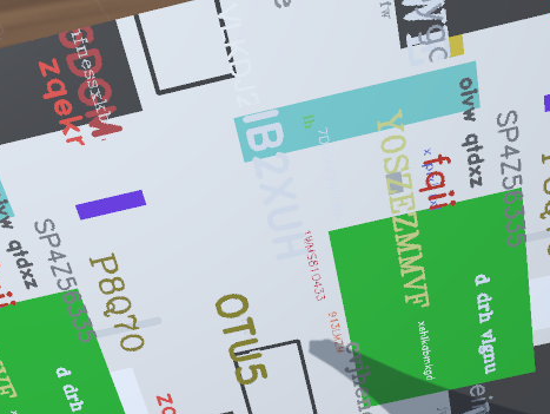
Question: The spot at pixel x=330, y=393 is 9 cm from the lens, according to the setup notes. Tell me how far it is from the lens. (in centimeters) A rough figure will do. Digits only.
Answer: 9

